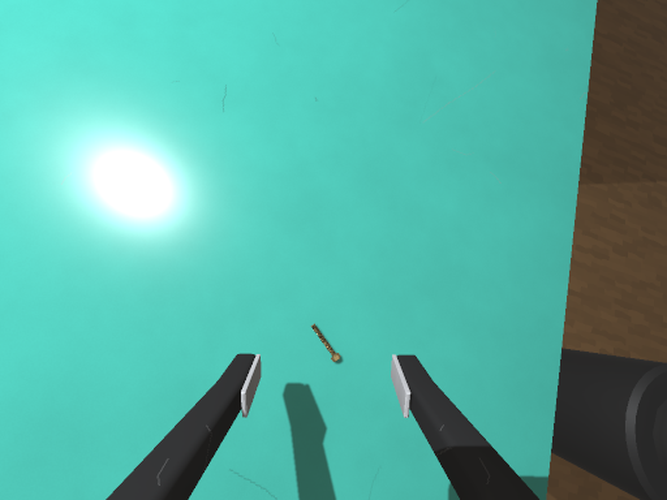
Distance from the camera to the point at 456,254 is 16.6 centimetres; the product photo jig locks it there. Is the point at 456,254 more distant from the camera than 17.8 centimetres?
No.
